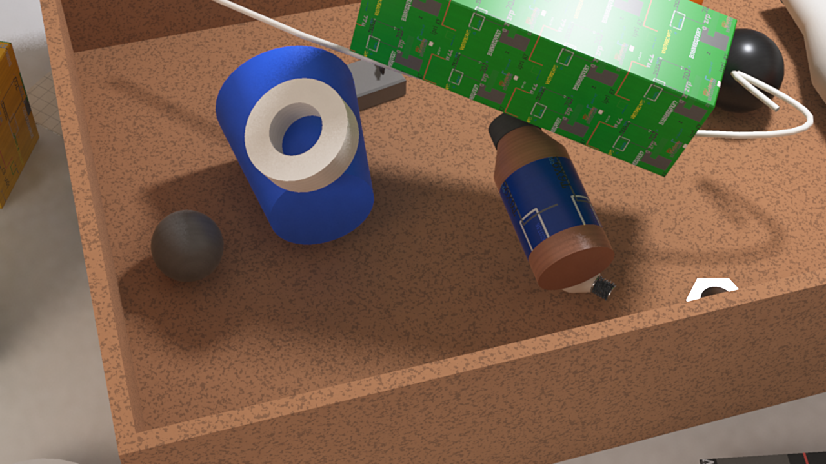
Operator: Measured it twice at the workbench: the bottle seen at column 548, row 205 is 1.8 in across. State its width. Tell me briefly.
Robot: No need to estimate: it's 1.8 in.
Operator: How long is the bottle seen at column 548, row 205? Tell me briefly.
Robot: 4.4 in.
